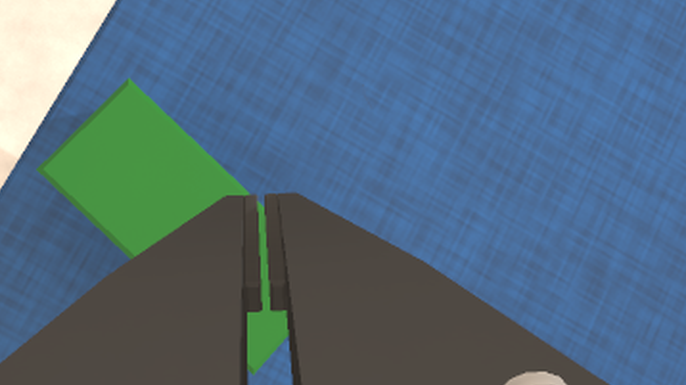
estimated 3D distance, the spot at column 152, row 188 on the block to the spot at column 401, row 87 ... 0.095 m
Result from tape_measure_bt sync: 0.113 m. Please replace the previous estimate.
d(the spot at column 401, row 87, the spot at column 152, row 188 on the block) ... 0.113 m
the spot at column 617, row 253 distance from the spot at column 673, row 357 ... 0.044 m
